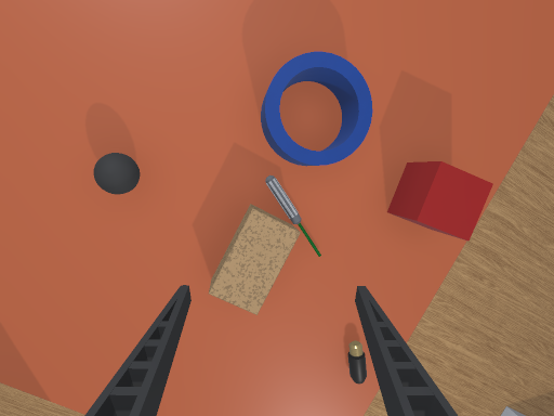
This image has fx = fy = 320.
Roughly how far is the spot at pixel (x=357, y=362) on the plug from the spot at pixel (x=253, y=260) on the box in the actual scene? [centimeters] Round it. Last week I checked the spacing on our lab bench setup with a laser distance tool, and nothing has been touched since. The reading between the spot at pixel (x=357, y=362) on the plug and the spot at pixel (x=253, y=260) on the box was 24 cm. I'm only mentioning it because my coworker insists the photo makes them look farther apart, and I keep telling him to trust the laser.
24 cm

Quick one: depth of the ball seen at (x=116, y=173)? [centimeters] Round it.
39 cm

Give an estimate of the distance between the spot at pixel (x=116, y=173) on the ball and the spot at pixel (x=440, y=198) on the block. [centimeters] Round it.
41 cm

